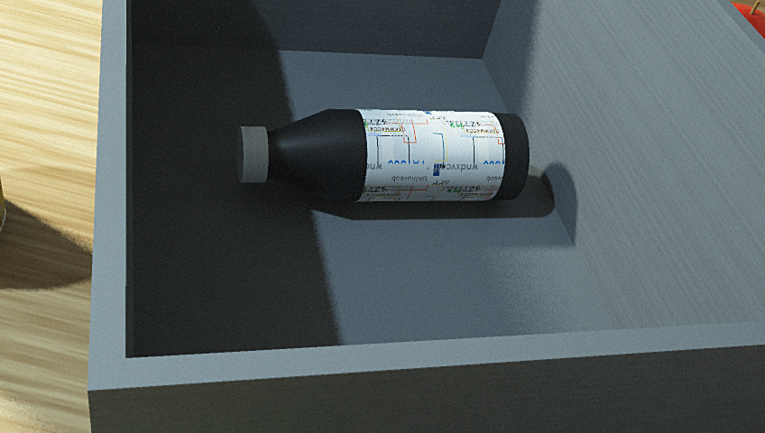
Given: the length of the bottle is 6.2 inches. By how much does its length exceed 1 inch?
5.2 inches

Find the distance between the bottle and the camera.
17 inches

